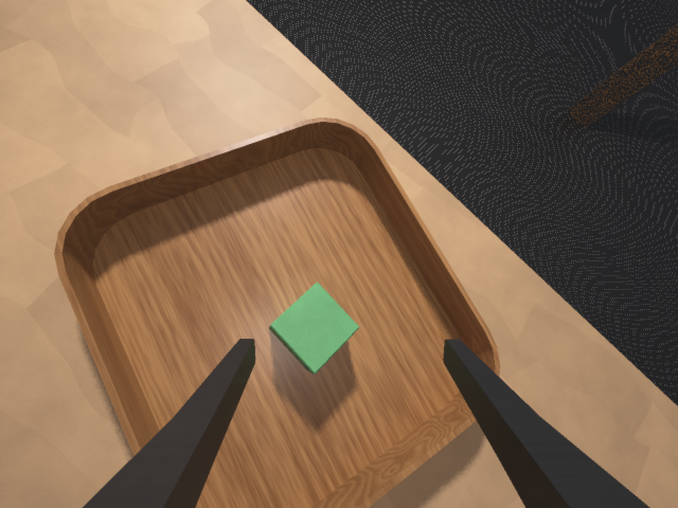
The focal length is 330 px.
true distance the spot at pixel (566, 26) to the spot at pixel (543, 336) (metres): 2.512
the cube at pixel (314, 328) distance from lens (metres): 0.226
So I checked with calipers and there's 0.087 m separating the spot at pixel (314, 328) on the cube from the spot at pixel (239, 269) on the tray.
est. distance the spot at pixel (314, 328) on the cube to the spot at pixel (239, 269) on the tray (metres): 0.087
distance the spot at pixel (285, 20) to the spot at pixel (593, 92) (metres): 1.556
